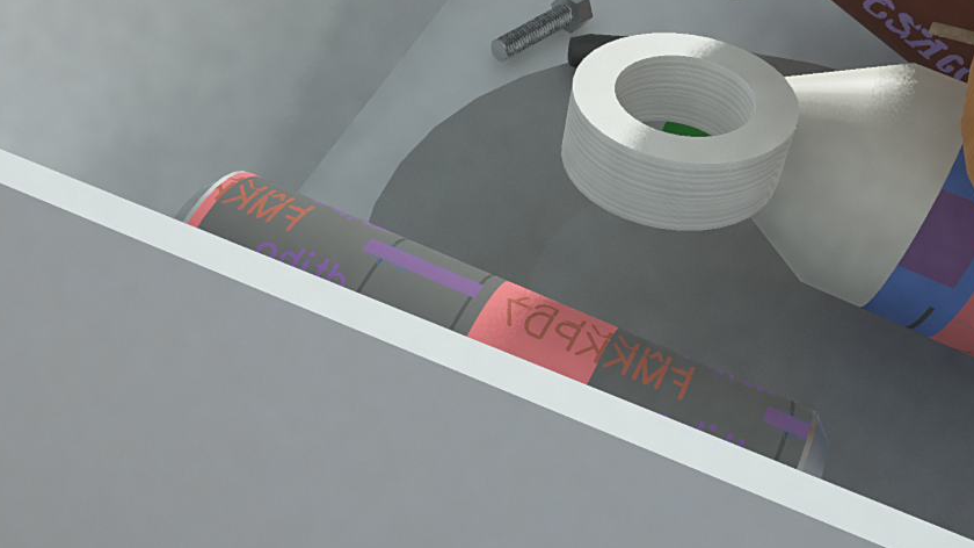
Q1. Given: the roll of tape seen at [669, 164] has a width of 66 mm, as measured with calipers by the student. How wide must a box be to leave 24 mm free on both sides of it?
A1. 114 mm.

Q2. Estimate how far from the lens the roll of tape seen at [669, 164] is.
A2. 375 mm.

